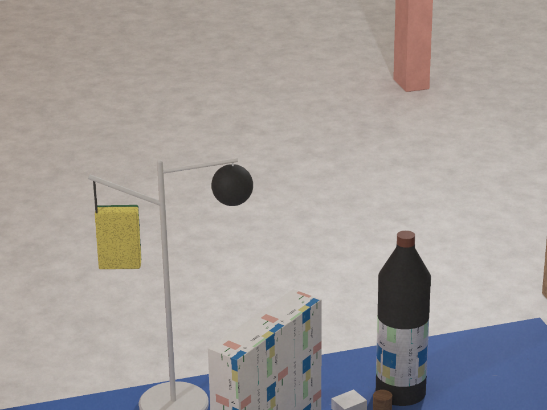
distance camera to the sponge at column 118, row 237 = 2.2 meters
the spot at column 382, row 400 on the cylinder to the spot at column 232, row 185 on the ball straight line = 0.5 meters
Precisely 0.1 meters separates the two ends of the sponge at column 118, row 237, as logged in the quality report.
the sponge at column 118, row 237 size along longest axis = 0.1 meters
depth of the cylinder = 2.1 meters
